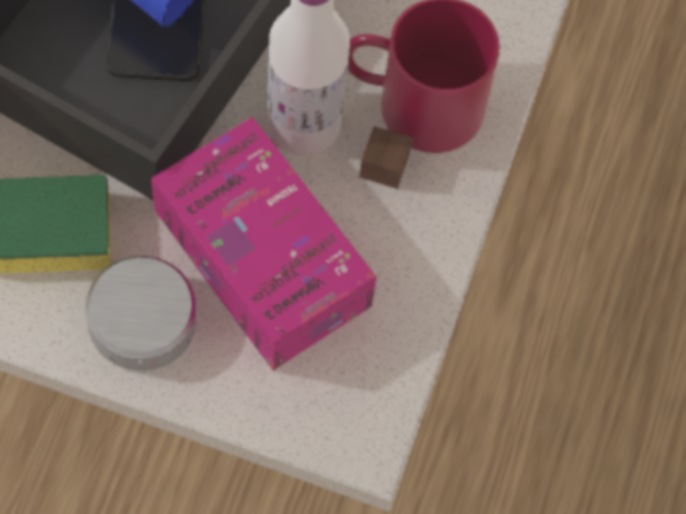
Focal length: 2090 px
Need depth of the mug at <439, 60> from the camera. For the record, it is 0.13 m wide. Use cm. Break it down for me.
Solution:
Real size = 13.0 cm (from the question)
Edges: (380, 106), (499, 41)
Apparent size = √((499 − 380)² + (106 − 41)²) = 136 px
Depth = focal length × real size ÷ apparent size = 2090 × 13.0 ÷ 136 = 199.8 cm
